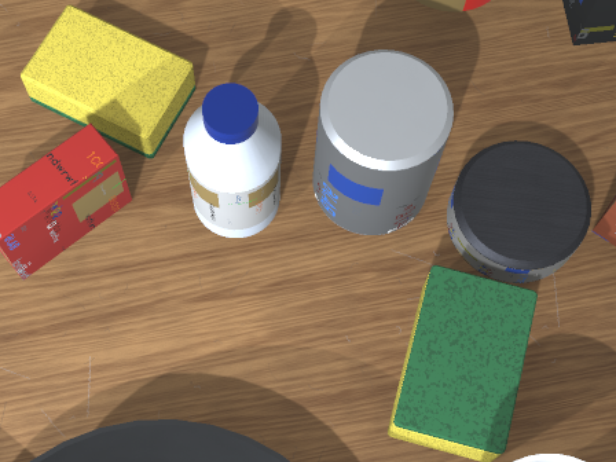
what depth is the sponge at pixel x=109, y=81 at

0.687m

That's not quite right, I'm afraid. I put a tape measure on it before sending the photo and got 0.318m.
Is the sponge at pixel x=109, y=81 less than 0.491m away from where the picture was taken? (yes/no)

Yes

